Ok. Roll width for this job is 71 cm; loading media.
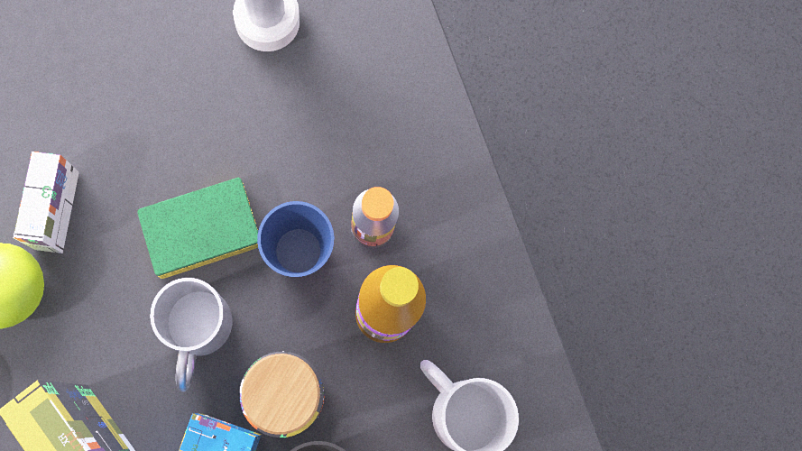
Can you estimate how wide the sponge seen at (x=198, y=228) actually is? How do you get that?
Distance from the camera ≈ 98.5 cm
Opposite edges: (187, 193), (210, 262)
Size in pixels = √((210 − 187)² + (262 − 193)²) = 73 px
Focal length ≈ 960 px
True size = distance from the camera × size in pixels / focal length = 98.5 × 73 / 960 = 7.5 cm
